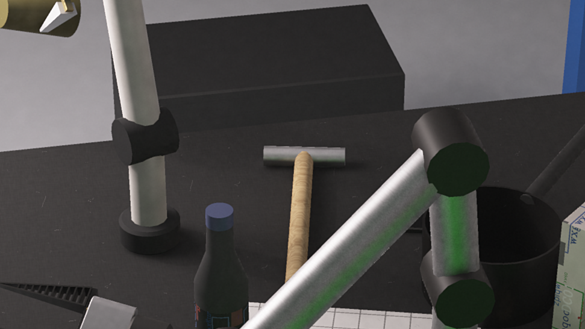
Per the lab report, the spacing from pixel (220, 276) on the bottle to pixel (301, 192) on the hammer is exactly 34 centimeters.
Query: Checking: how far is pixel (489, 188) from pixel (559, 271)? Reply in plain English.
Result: I get 17 centimeters.
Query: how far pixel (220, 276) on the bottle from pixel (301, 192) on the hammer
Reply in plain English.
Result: The answer is 34 centimeters.
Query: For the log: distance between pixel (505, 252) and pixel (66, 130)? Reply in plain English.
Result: Straight line: 151 centimeters.
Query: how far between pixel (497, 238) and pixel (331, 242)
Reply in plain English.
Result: It comes to 41 centimeters.
